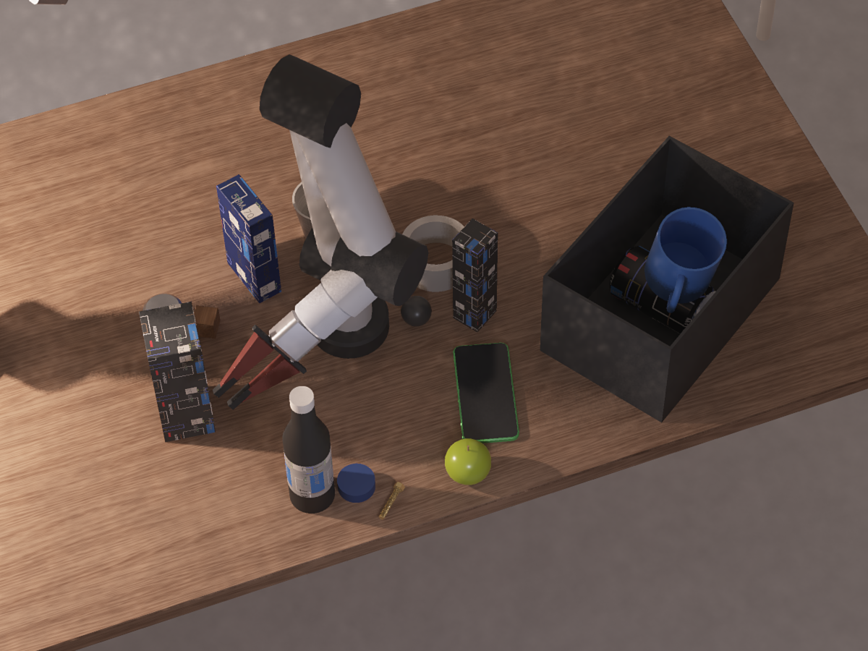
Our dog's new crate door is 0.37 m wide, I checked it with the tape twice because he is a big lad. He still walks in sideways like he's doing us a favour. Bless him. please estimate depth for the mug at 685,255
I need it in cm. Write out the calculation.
Real size ≈ 13.5 cm
Endpoints: (664, 299), (705, 211)
Size in pixels = sqrt((705 - 664)^2 + (299 - 211)^2) = 97 px
Focal length ≈ 2230 px
Distance from the camera = focal length * real size / size in pixels = 2230 * 13.5 / 97 = 310.4 cm
